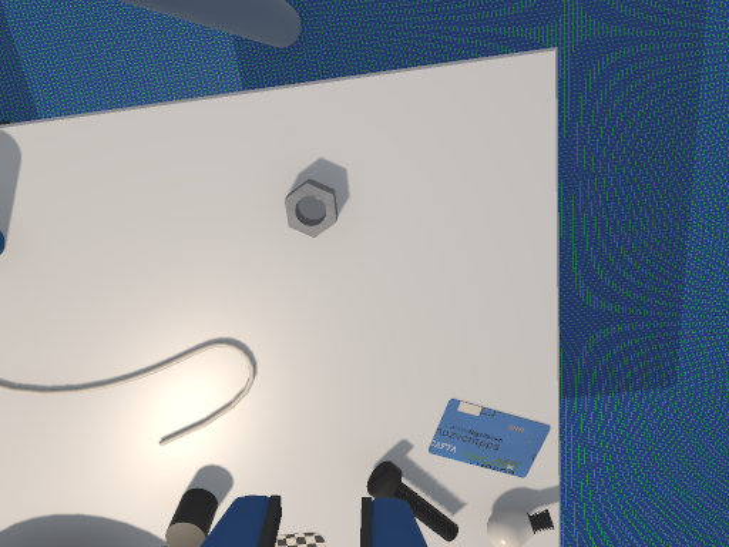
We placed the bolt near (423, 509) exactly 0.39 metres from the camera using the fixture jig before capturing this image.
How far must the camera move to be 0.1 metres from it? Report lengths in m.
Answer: That would be 0.29 metres.
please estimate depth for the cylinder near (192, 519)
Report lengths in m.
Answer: The depth is 0.382 metres.
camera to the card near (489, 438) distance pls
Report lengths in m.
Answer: The camera is 0.389 metres from the card near (489, 438).
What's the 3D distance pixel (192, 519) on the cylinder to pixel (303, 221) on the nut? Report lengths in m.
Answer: Straight line: 0.231 metres.
